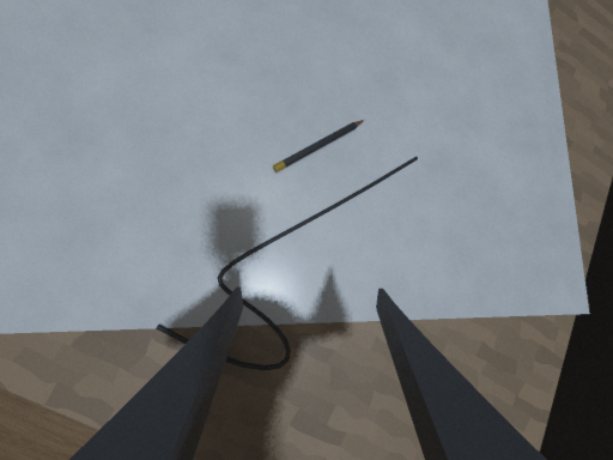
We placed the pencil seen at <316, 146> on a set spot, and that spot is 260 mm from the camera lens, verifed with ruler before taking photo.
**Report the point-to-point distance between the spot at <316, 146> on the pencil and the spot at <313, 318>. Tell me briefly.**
162 mm

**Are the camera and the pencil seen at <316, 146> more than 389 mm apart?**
No.

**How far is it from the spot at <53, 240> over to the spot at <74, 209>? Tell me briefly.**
29 mm

